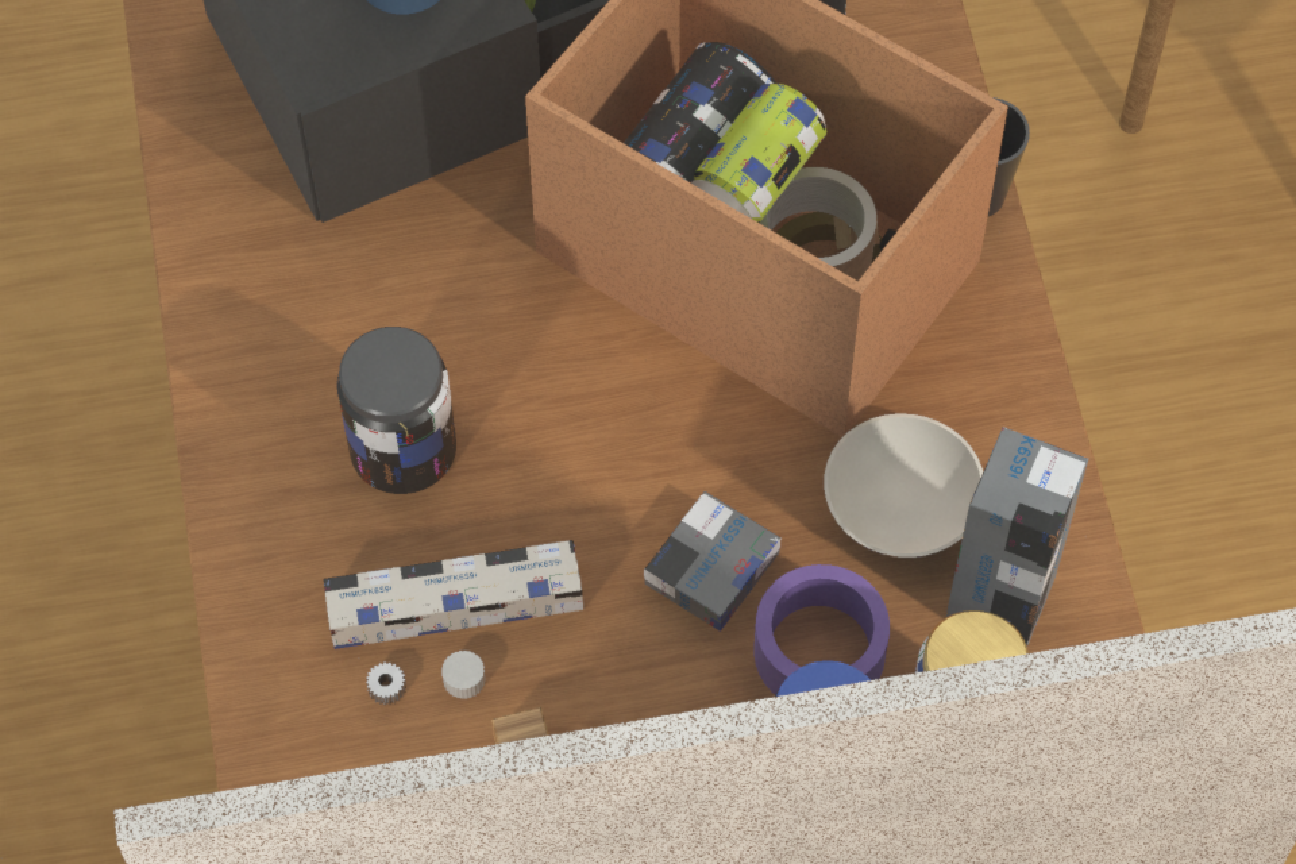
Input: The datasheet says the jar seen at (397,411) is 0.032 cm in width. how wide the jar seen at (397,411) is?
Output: It looks closer to 8 cm, so I'd double-check that 0.032 cm.
